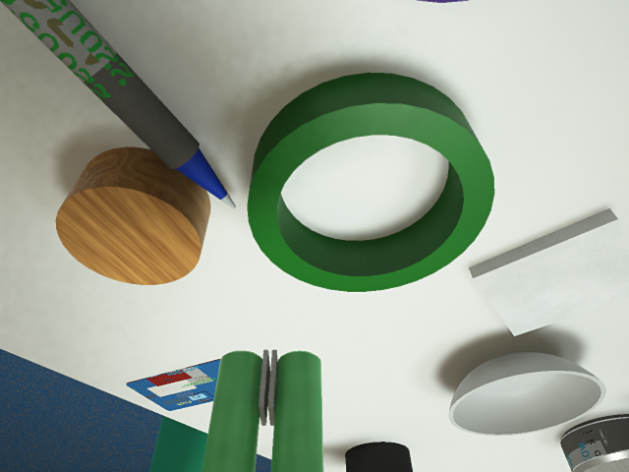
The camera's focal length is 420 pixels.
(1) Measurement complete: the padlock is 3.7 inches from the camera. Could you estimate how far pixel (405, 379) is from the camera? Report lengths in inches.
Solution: 13 inches
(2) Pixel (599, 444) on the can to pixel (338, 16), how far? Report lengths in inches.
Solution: 16 inches
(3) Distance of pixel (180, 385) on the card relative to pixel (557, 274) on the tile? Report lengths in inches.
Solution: 11 inches
